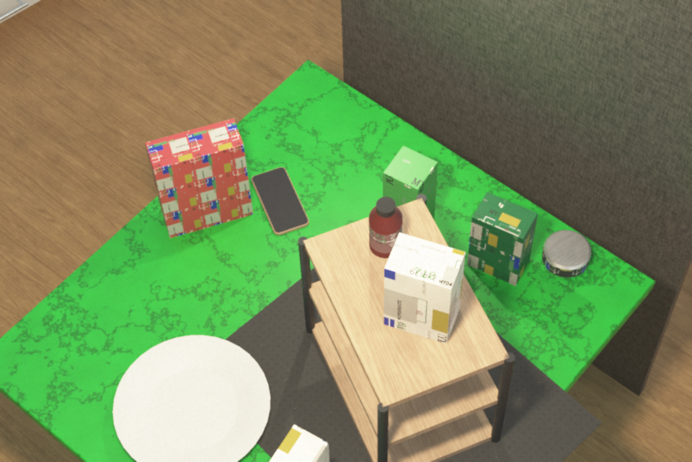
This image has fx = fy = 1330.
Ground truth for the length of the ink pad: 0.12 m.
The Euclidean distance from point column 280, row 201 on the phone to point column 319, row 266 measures 0.43 m.
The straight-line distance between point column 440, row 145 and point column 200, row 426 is 0.73 m.
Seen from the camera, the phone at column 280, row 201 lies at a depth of 2.48 m.
